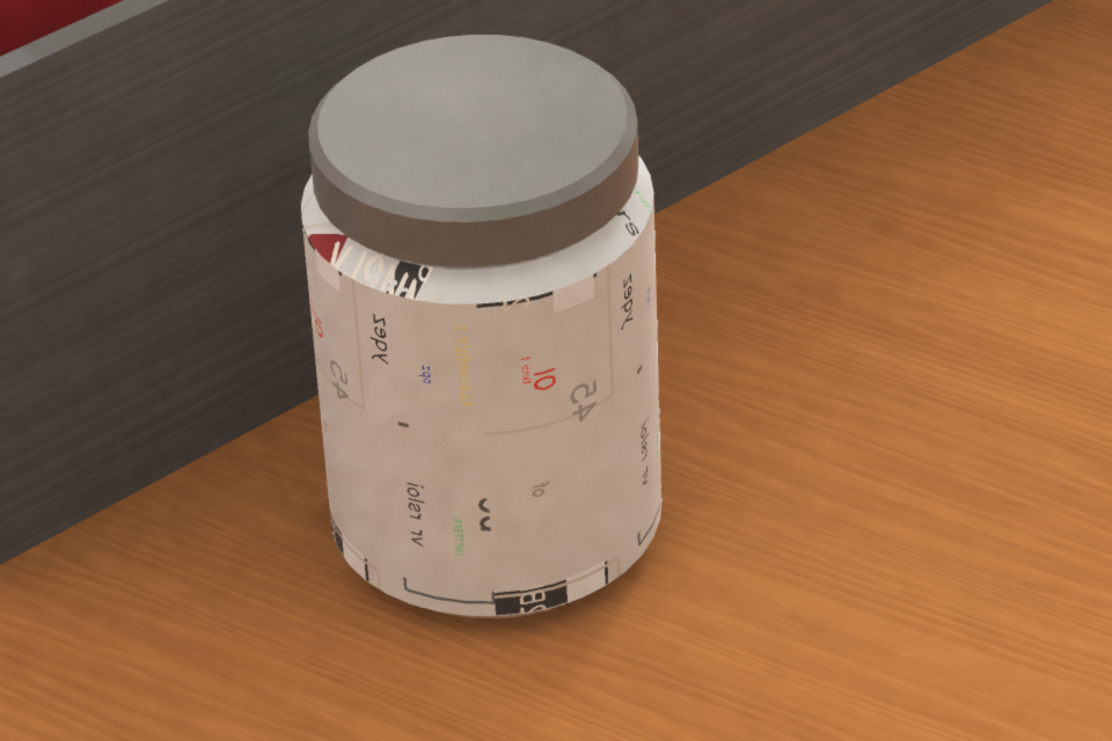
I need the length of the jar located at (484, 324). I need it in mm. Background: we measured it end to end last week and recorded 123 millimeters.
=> 123
